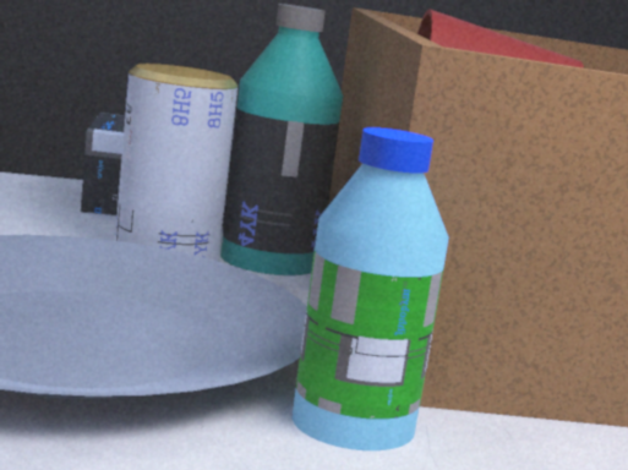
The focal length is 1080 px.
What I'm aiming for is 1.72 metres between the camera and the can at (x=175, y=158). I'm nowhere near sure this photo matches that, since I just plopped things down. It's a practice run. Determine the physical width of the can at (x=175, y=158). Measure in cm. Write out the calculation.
Distance from the camera ≈ 66.5 cm
Opposite edges: (122, 155), (228, 167)
Apparent size = √((228 − 122)² + (167 − 155)²) = 107 px
Real size = distance from the camera × apparent size ÷ focal length = 66.5 × 107 ÷ 1080 = 6.6 cm
